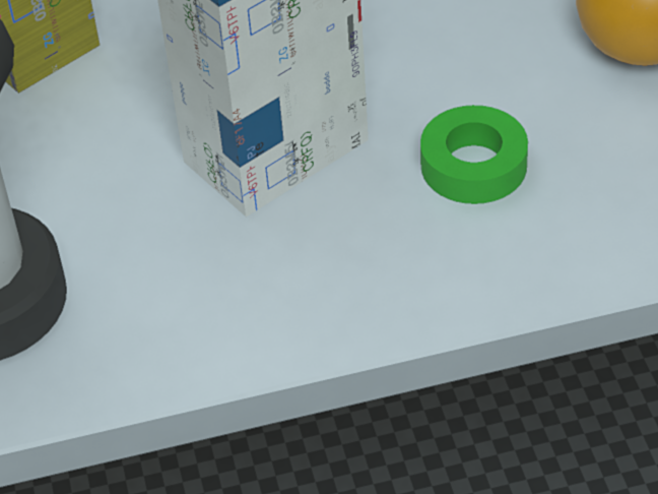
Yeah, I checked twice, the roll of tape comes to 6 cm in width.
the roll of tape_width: 6 cm
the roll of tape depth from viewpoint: 97.8 cm
